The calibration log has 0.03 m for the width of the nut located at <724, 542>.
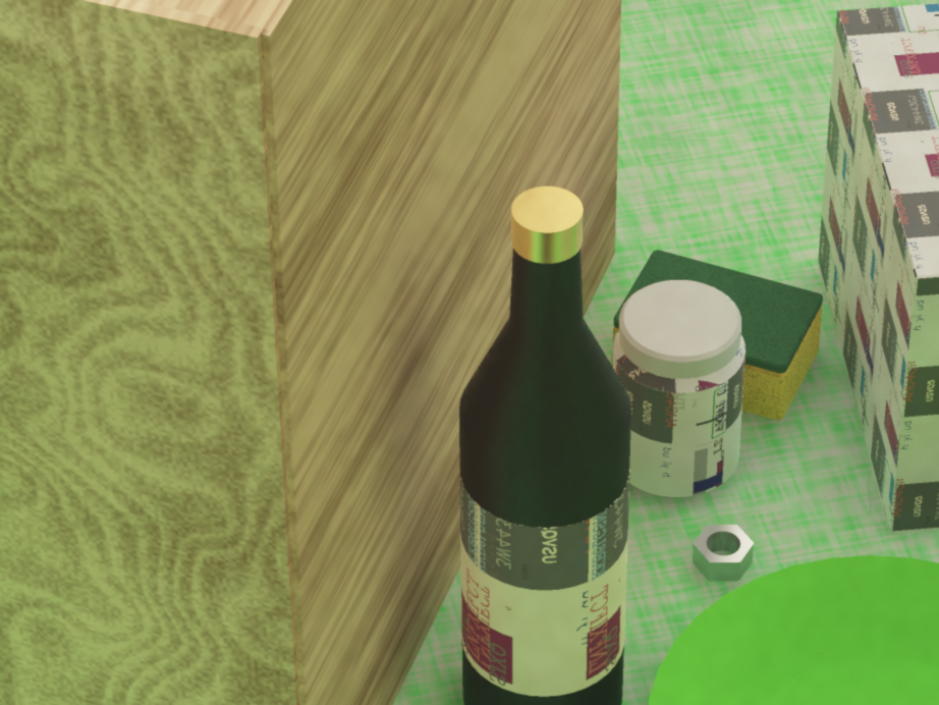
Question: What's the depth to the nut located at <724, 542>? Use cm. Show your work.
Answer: True span = 3.0 cm (your figure)
Endpoints: (693, 553), (752, 553)
Span in pixels = 752 - 693 = 59 px
Focal length: about 3690 px
Depth = focal length * true span / span in pixels = 3690 * 3.0 / 59 = 187.6 cm
